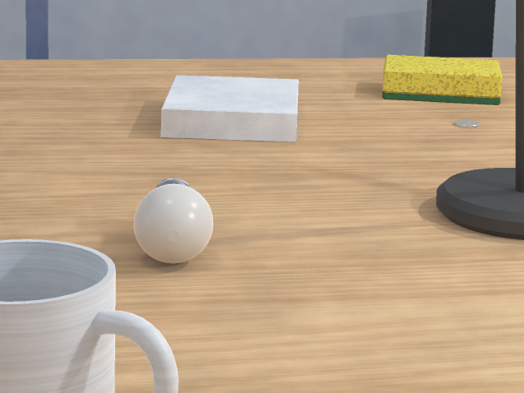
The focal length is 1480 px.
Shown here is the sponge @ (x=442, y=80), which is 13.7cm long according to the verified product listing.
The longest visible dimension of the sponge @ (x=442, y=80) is 13.7cm.
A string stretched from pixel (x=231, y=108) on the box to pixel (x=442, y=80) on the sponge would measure 31cm.
